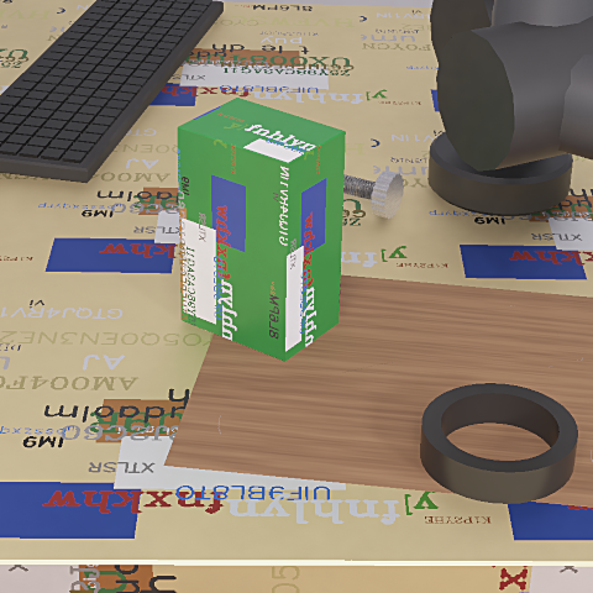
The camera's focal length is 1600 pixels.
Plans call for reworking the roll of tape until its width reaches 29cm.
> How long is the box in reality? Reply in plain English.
About 17.1cm.
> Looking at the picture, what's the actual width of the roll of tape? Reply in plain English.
I'd estimate 9.7cm.
